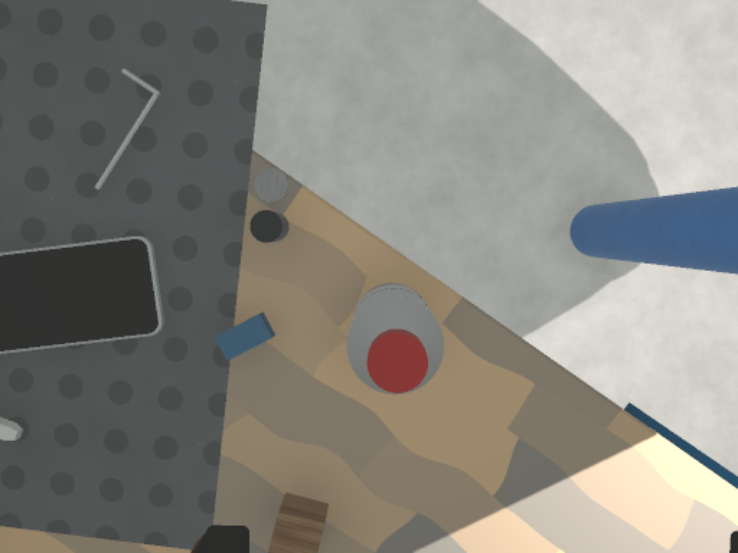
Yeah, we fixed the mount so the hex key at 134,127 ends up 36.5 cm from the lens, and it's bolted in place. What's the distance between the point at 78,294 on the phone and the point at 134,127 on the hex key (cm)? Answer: 10.2 cm
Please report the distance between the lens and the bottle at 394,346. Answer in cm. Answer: 25.2 cm
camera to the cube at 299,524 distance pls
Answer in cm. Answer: 35.5 cm
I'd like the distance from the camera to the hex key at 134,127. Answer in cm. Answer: 36.5 cm
